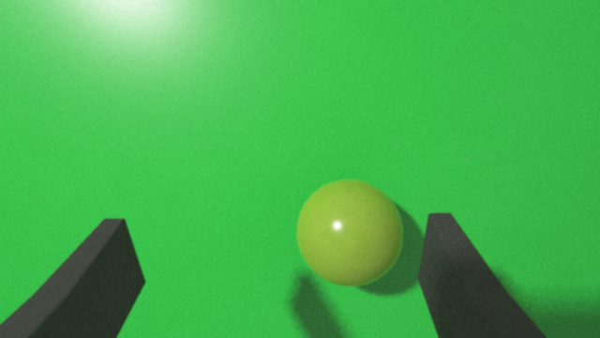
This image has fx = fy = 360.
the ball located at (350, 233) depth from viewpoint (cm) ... 13
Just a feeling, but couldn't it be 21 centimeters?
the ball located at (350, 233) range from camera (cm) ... 13
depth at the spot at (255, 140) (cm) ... 17
